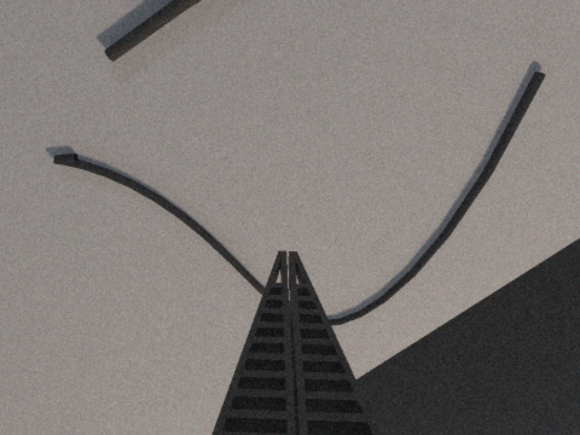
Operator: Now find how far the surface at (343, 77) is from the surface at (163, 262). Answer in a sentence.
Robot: The 3D distance between the surface at (163, 262) and the surface at (343, 77) comes to 14.6 centimetres.
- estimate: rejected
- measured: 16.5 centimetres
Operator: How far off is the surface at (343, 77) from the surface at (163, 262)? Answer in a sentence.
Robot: The surface at (163, 262) and the surface at (343, 77) are 16.5 centimetres apart.
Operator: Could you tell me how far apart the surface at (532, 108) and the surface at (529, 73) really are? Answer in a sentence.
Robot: Measured point to point, the surface at (532, 108) and the surface at (529, 73) are 2 centimetres apart.
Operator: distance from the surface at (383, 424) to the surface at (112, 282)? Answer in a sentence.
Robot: As the crow flies, the surface at (383, 424) to the surface at (112, 282) is 253.9 centimetres.
